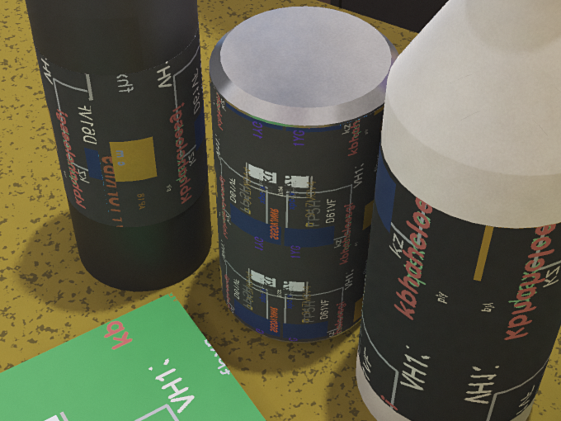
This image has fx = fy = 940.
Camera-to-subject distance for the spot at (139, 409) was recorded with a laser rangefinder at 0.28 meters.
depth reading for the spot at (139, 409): 0.28 meters
